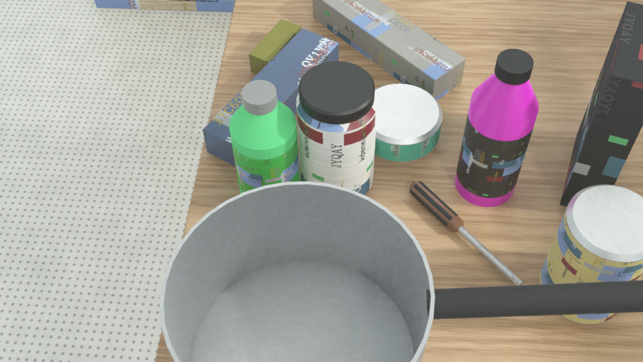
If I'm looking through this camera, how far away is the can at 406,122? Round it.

75 cm

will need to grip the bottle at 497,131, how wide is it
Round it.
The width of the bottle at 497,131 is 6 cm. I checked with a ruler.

6 cm

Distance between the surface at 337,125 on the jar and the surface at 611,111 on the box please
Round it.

24 cm

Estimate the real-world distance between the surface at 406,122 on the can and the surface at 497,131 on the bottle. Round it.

13 cm

